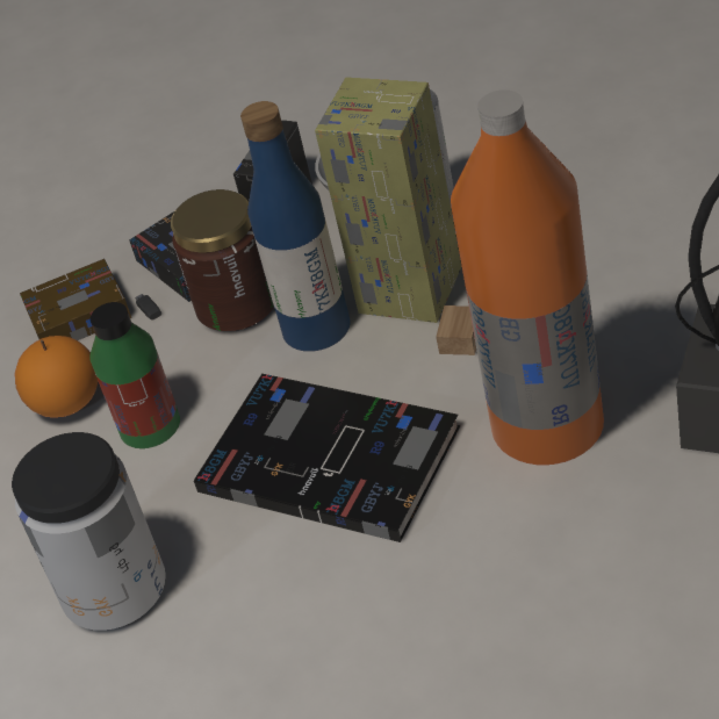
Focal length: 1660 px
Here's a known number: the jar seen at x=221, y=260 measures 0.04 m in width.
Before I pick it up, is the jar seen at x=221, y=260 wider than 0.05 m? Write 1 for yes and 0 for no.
0

